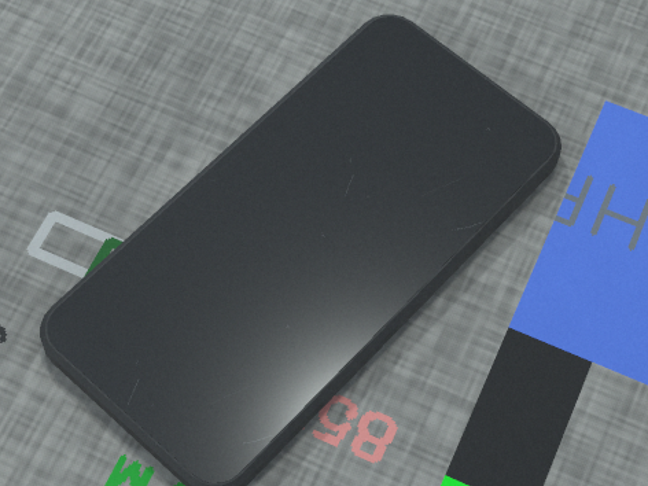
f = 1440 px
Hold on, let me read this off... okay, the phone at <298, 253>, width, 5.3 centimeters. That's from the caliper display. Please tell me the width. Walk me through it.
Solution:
Physical size ≈ 5.3 cm, as given
No estimate is needed, so the answer is 5.3 cm.
